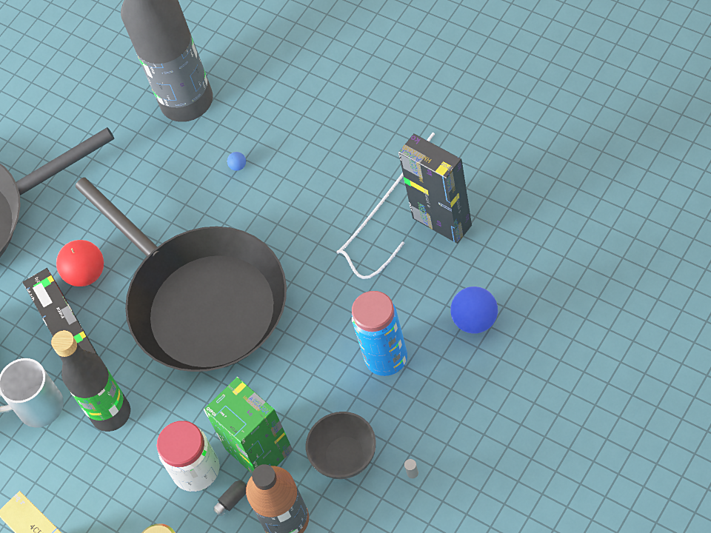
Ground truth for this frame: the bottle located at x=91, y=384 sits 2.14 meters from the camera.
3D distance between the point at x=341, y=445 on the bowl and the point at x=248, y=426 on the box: 0.17 meters
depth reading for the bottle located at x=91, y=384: 2.14 meters
